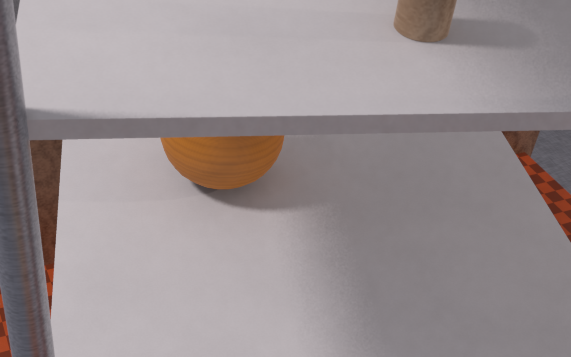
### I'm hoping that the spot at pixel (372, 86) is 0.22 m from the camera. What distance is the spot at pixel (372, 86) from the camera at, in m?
0.243 m.

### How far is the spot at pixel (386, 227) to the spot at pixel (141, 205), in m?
0.118 m.

